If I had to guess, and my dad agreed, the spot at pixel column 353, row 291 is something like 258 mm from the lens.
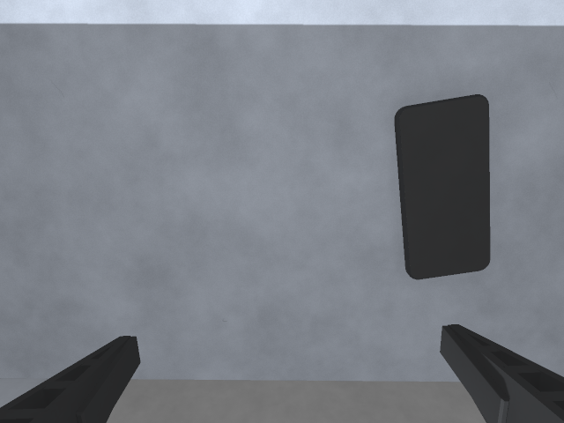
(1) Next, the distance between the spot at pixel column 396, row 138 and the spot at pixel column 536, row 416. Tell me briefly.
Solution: Around 224 mm, point to point.
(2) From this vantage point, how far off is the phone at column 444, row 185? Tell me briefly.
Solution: About 266 mm.
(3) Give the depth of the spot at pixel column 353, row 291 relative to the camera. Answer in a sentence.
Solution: It's roughly 298 mm from the lens.
